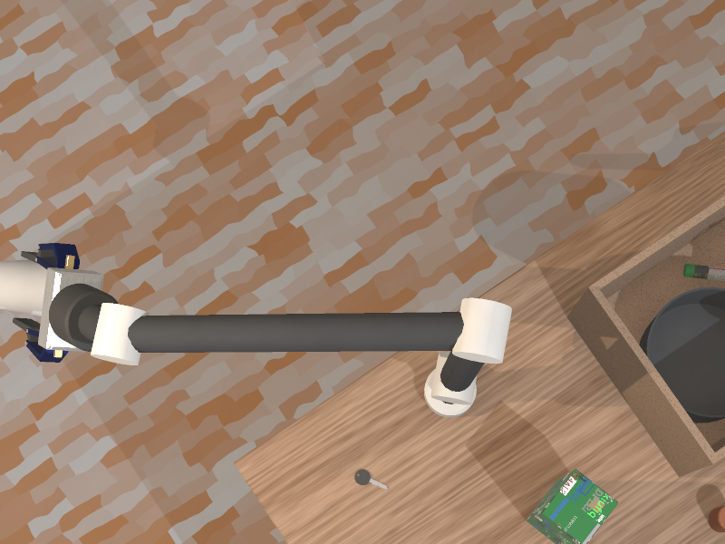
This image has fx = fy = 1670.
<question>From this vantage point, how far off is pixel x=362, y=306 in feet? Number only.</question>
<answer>10.3</answer>
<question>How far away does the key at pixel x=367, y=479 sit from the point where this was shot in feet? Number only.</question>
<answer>7.2</answer>
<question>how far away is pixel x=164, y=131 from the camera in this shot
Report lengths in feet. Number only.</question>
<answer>10.6</answer>
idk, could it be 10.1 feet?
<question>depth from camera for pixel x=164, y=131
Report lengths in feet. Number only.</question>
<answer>10.6</answer>
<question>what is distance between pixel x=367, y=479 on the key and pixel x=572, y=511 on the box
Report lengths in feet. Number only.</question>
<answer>1</answer>
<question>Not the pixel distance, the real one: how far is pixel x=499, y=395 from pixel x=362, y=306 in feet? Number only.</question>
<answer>3.1</answer>
